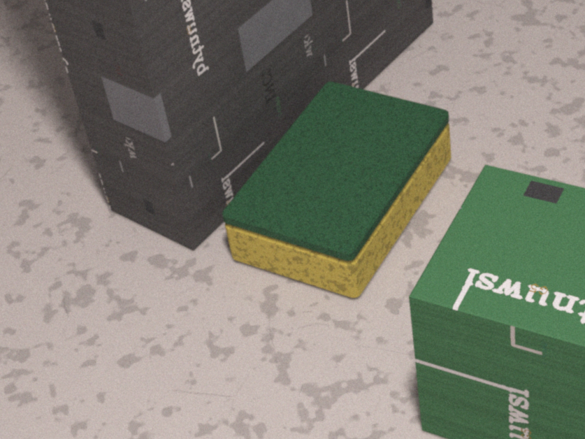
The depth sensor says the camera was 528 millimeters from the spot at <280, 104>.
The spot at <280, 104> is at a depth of 528 millimeters.
